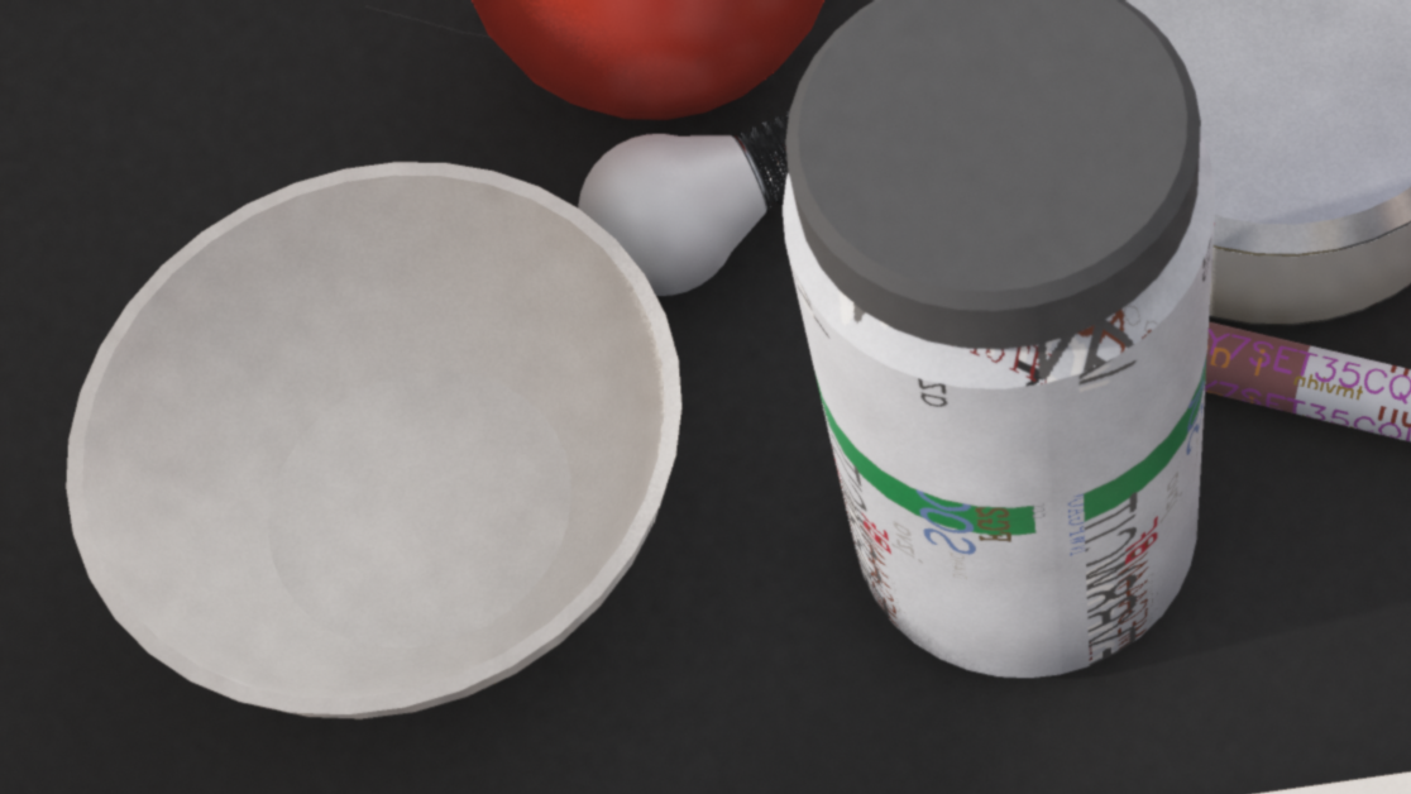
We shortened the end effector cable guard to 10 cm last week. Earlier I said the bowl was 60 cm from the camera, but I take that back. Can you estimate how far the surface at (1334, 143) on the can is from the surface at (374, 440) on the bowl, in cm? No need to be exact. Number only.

20

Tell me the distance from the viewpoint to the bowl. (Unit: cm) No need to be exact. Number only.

51

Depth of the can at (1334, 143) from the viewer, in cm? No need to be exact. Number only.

48

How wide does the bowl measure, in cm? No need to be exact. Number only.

11

